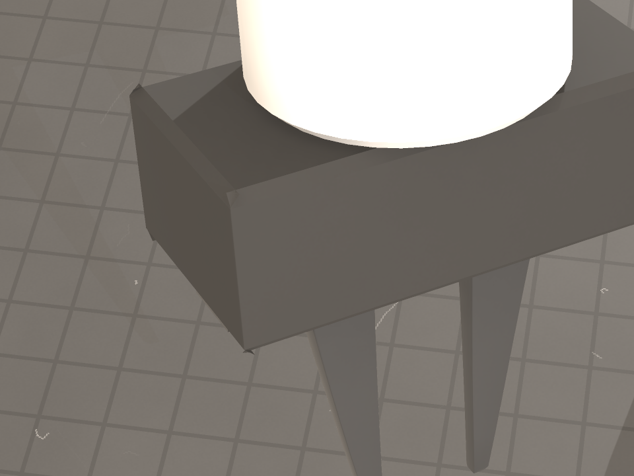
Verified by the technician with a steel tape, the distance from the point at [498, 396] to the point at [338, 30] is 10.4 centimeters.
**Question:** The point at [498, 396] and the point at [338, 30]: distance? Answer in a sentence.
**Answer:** As the crow flies, the point at [498, 396] to the point at [338, 30] is 10.4 centimeters.

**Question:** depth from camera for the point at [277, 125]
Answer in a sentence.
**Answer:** The point at [277, 125] has a depth from the camera of 33.8 centimeters.

